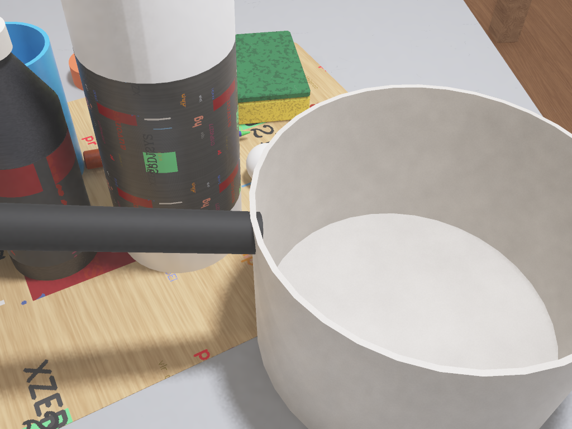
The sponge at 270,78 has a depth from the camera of 20.9 in.
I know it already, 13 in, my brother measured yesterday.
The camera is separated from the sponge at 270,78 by 13 in.
